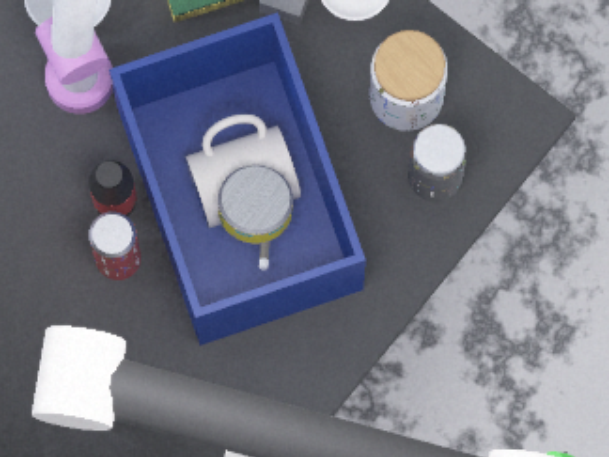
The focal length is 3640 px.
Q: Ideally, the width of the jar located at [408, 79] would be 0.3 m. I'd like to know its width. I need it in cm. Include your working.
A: Depth ≈ 411.0 cm
Edges: (371, 80), (444, 80)
Apparent span = 444 - 371 = 73 px
Actual span = depth · apparent span / focal length = 411.0 · 73 / 3640 = 8.2 cm
